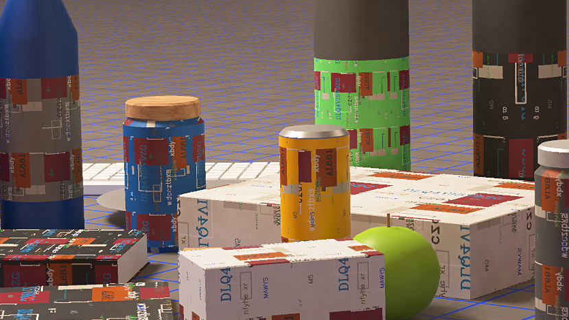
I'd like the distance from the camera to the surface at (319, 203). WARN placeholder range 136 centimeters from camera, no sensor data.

roughly 154 centimeters

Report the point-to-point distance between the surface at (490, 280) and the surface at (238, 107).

roughly 131 centimeters

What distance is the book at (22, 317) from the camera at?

roughly 148 centimeters

